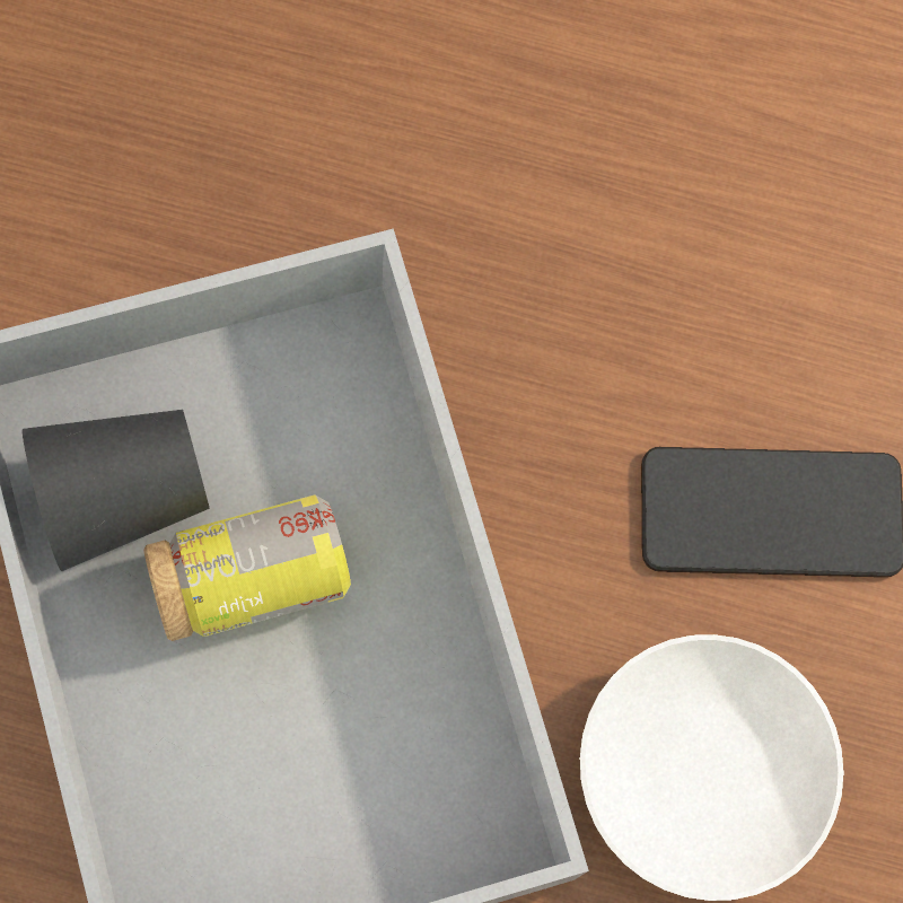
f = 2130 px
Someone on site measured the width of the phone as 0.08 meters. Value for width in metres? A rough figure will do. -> 0.08 meters wide.
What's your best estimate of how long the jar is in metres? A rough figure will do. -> 0.11 meters.
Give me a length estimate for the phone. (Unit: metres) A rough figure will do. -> 0.17 meters end to end.
